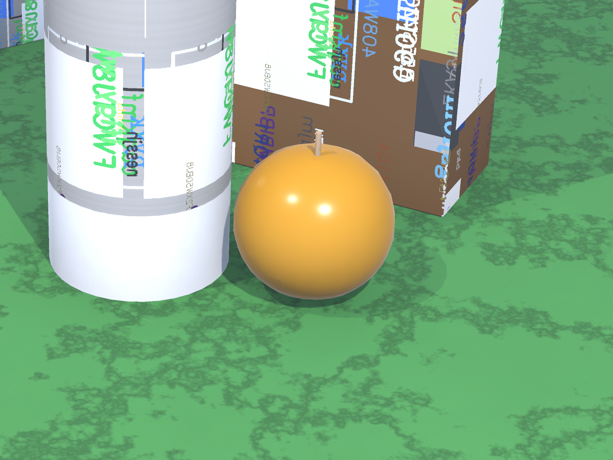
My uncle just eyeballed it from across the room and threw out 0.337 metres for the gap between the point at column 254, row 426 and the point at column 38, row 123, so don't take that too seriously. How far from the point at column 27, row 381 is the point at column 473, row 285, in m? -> 0.195 metres
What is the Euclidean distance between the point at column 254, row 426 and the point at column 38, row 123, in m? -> 0.265 metres
